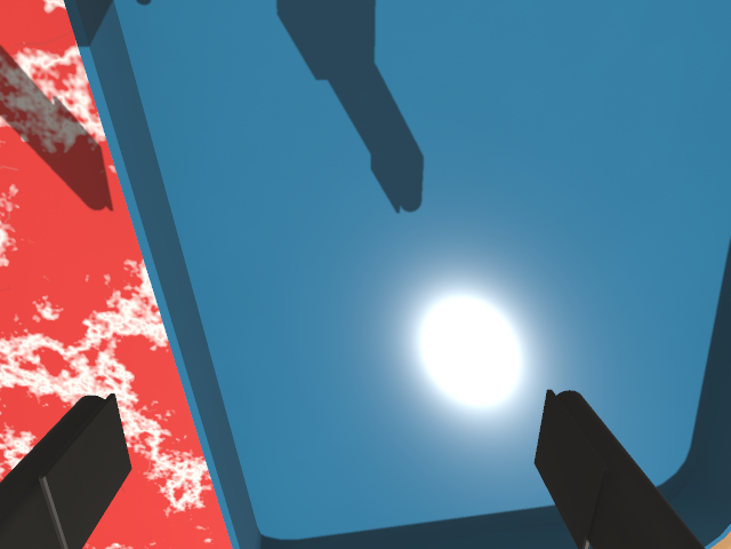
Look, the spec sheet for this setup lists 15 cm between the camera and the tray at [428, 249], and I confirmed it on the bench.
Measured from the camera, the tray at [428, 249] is 15 cm away.
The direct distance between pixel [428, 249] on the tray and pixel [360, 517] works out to 12.4 cm.
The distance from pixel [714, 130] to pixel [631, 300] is 6.1 cm.
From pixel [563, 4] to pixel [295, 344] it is 13.7 cm.
